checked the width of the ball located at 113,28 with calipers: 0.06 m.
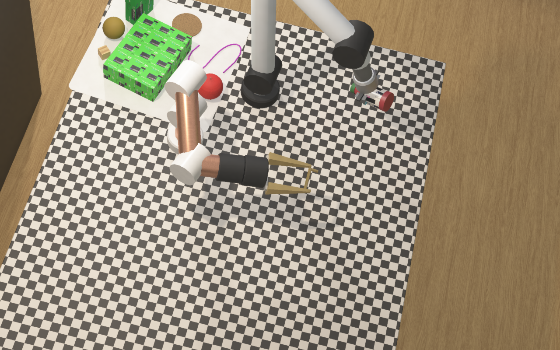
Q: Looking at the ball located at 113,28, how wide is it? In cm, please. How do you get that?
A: Real span = 6.0 cm (from the question)
There's nothing to calculate: the width is 6.0 cm.
